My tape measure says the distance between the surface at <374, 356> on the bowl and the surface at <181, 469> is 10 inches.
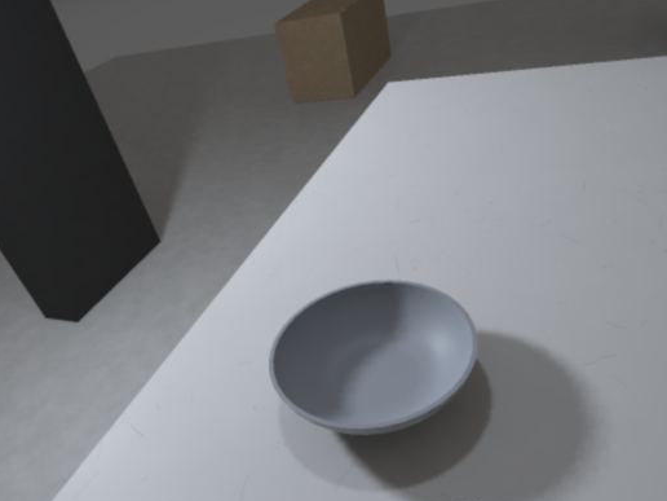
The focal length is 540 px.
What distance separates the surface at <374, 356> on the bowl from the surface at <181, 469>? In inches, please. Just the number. 10
